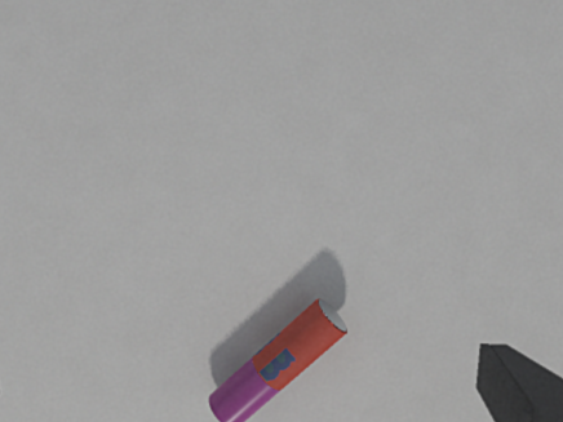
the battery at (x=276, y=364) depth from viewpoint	187 millimeters
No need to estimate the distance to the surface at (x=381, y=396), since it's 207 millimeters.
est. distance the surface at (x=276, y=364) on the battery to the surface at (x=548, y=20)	129 millimeters
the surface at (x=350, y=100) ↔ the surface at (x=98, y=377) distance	123 millimeters
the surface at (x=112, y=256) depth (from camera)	190 millimeters
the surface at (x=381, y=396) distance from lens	207 millimeters
